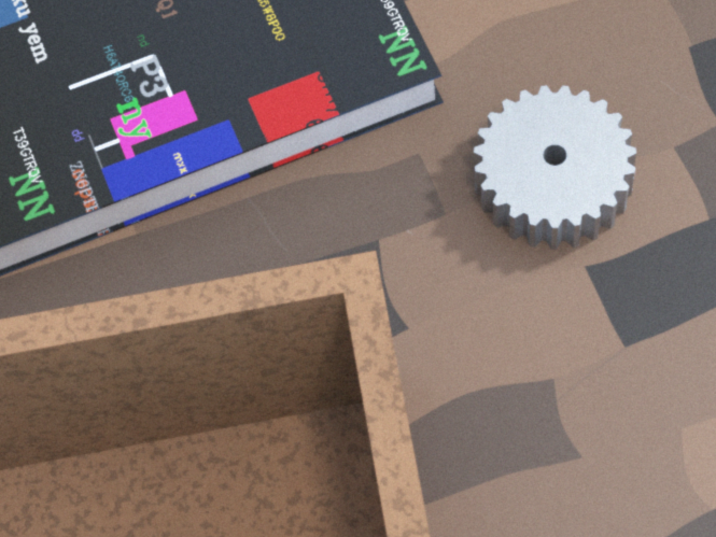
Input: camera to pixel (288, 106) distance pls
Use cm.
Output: 49.5
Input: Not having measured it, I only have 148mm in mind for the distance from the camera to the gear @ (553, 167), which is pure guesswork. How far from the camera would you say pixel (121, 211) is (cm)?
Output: 49.5
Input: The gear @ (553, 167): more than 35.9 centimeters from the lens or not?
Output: yes
